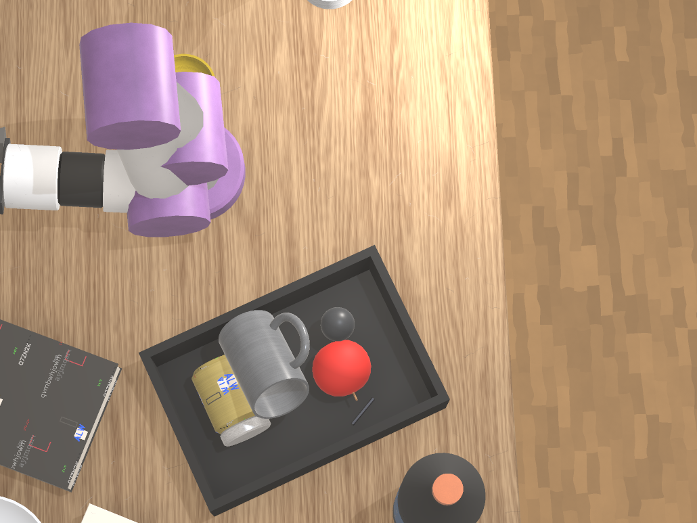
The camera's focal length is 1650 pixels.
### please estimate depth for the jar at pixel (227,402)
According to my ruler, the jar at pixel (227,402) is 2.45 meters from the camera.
2.45 meters

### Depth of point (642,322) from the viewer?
3.61 meters

